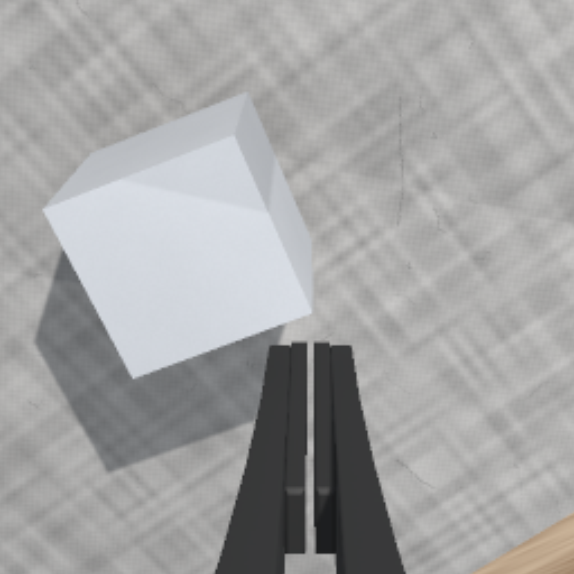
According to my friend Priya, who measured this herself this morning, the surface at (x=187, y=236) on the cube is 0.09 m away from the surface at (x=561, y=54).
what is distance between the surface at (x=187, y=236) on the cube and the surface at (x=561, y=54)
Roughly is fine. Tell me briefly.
From what you told me, 0.09 m.
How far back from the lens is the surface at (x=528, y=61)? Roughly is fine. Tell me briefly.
0.18 m from the camera.
